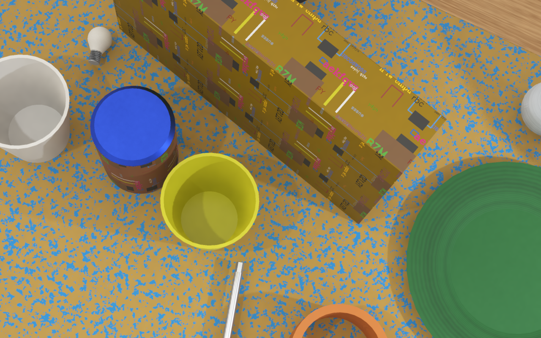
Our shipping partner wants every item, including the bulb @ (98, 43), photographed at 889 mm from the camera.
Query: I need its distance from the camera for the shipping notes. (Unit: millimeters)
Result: 863 mm
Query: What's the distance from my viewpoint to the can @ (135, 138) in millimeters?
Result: 748 mm
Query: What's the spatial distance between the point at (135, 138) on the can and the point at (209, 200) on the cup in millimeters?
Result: 128 mm
